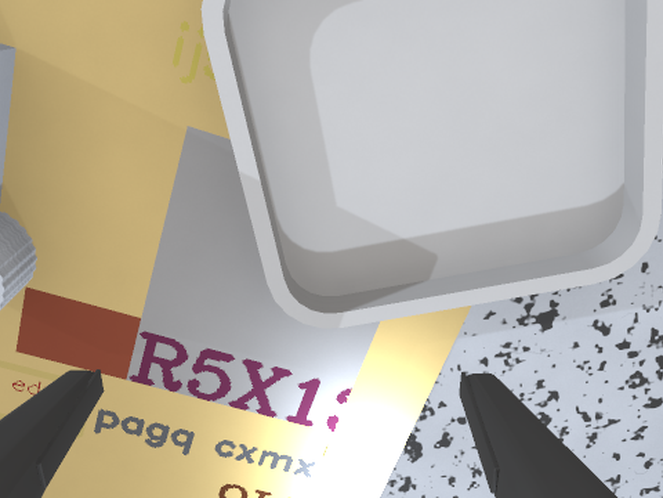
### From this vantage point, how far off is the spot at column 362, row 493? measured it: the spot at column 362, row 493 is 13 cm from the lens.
13 cm.

